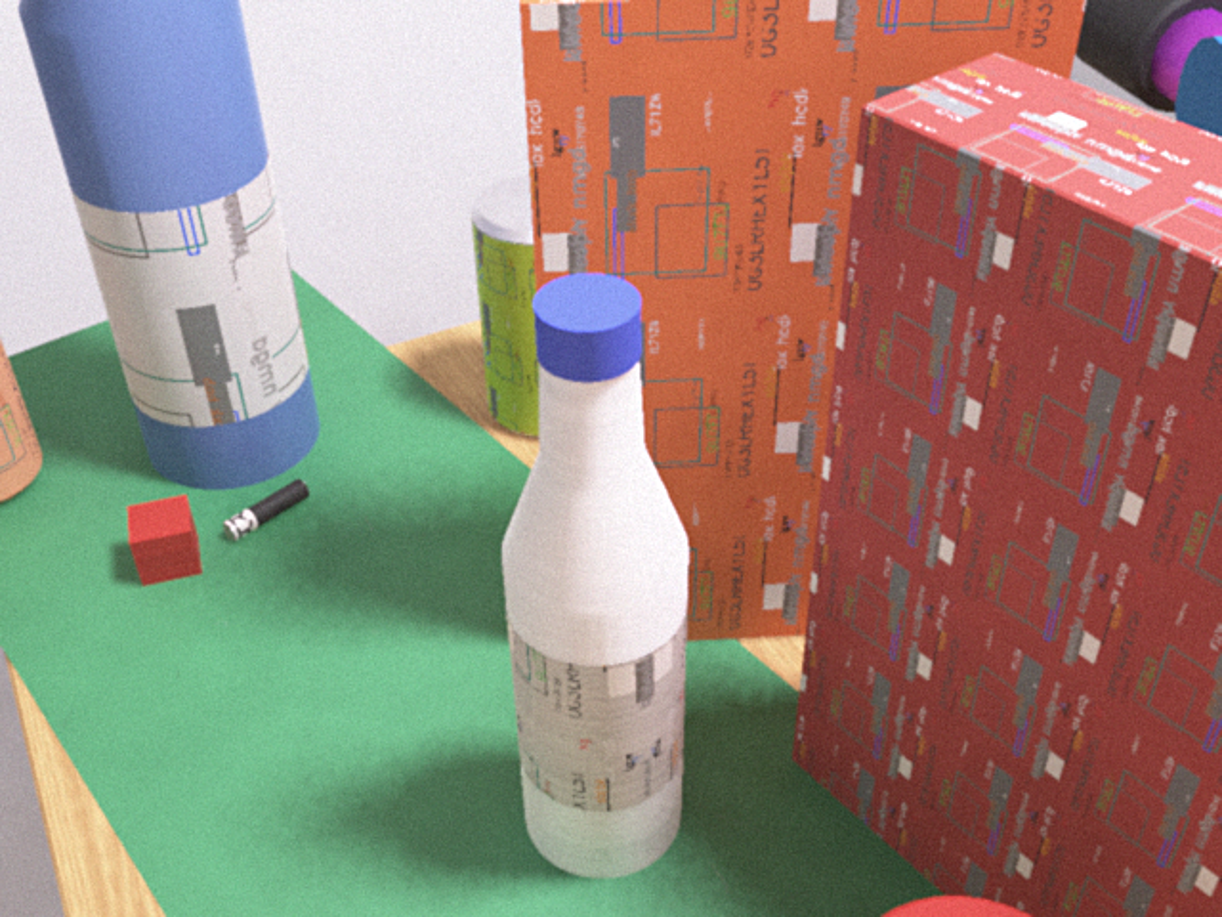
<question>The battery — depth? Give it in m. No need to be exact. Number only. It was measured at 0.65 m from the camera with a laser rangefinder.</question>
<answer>0.65</answer>
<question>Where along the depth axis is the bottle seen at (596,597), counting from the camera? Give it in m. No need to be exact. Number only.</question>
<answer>0.41</answer>
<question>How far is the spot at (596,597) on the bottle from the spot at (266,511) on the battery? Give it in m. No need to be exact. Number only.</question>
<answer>0.29</answer>
